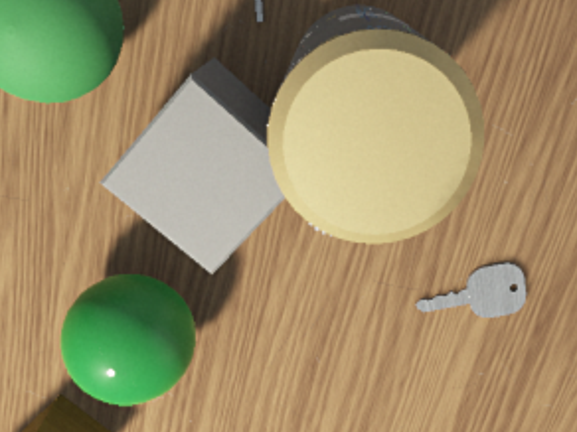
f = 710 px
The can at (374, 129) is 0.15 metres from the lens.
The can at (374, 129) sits 0.15 metres from the camera.
